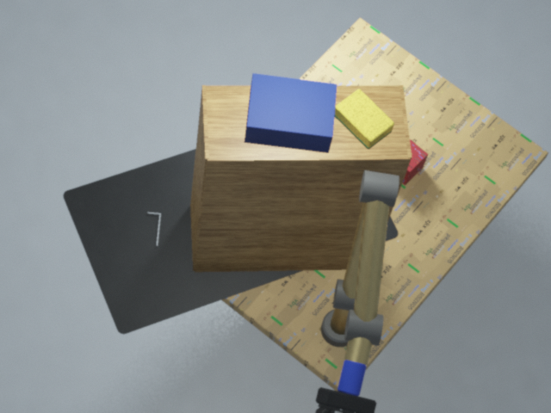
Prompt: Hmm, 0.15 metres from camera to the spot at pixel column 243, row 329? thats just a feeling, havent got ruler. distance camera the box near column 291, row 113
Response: 2.77 metres.

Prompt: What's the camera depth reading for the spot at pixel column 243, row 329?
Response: 3.96 metres.

